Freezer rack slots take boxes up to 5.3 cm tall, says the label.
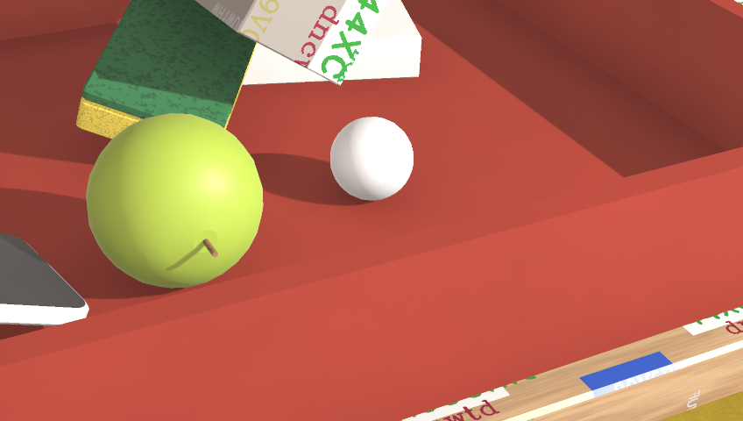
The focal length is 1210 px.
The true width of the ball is 3.9 cm.
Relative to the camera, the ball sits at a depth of 55.8 cm.
